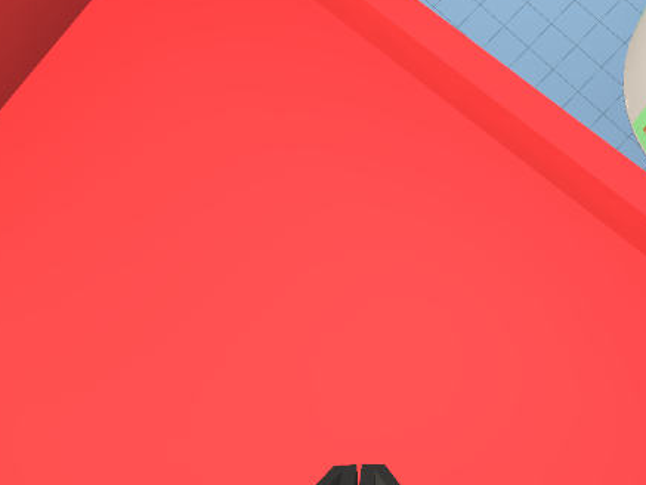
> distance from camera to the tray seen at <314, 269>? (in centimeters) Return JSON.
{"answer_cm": 22.1}
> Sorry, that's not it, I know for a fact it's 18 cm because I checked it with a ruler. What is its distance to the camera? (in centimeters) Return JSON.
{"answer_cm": 18}
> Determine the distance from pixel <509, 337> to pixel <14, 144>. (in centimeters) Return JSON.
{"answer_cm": 11.1}
